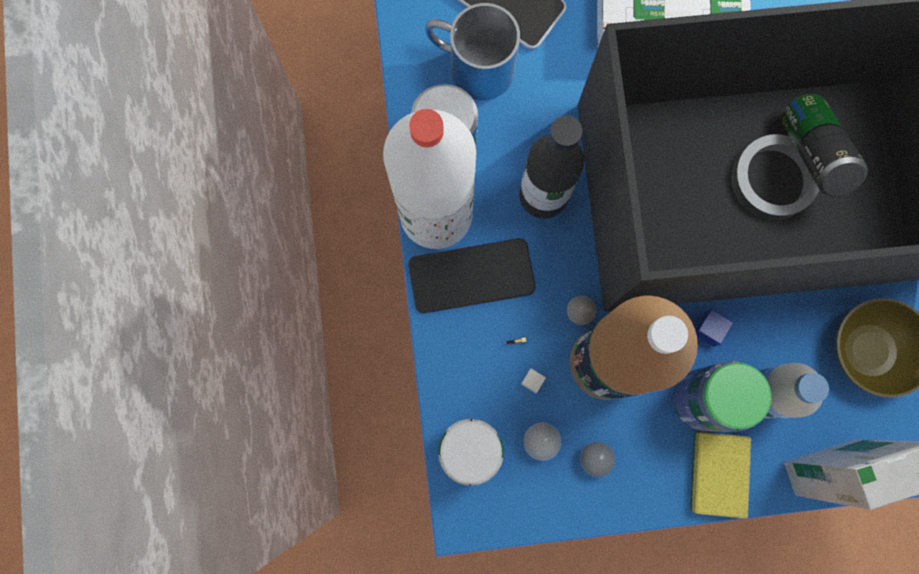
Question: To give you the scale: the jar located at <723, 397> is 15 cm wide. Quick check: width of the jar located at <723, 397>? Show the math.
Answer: Physical span = 15.0 cm (from the question)
So the width is 15.0 cm.
